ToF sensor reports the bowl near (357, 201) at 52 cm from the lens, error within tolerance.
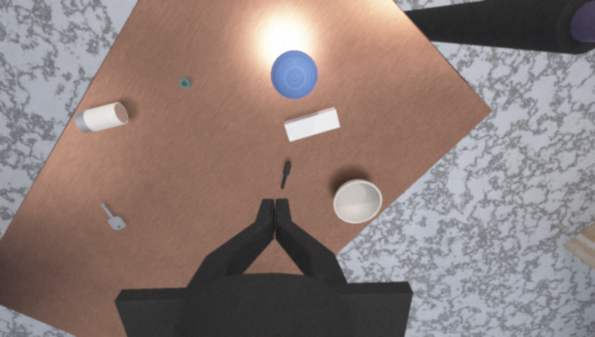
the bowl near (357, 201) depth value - 52 cm
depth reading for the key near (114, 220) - 51.2 cm
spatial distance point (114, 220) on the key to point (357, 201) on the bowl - 40.9 cm
